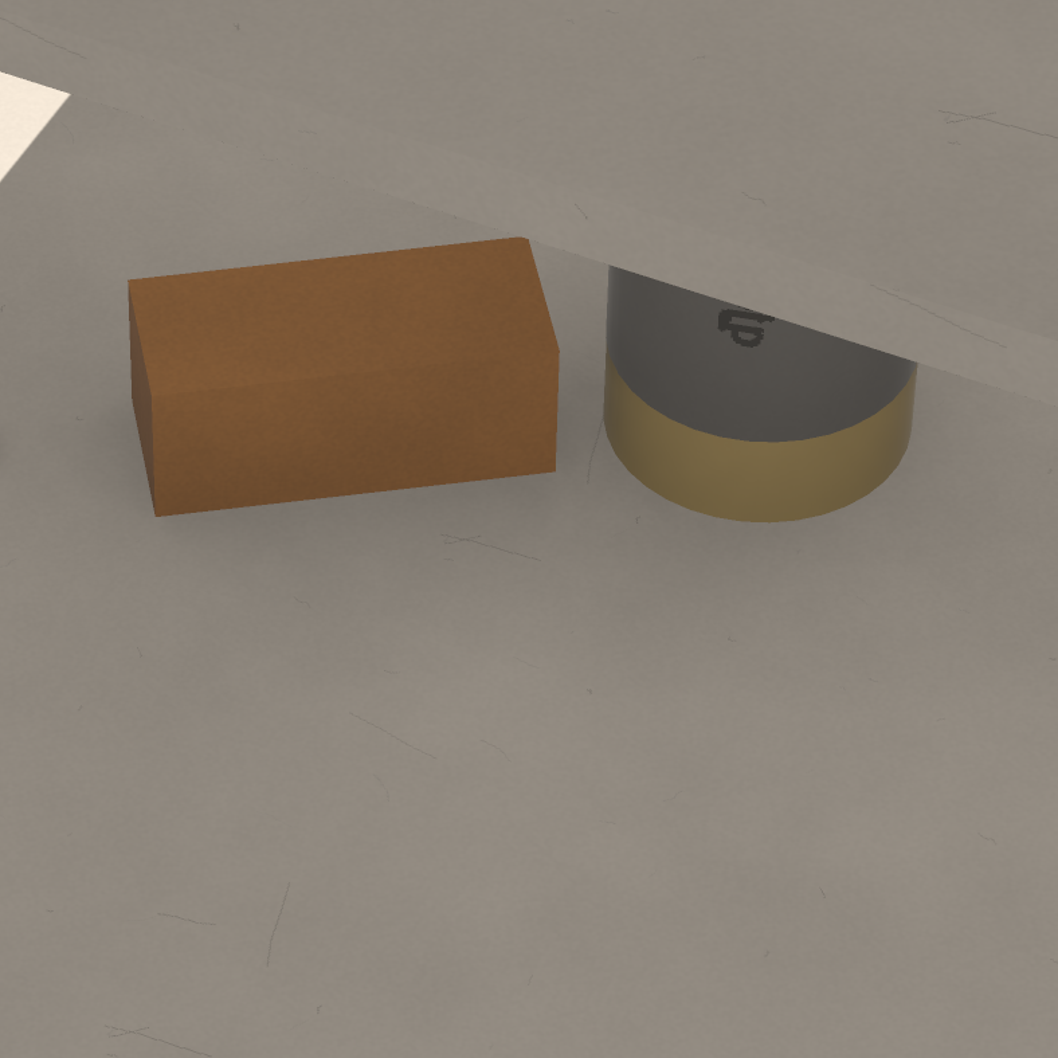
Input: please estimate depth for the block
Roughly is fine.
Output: about 0.79 metres
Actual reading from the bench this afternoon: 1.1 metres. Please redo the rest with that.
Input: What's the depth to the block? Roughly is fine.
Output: 1.1 metres
